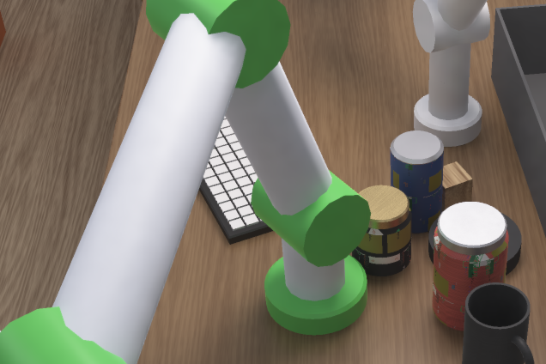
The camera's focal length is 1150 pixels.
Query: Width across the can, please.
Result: 0.06 m.
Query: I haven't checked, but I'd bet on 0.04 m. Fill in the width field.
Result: 0.06 m.
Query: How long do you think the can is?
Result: 0.13 m.
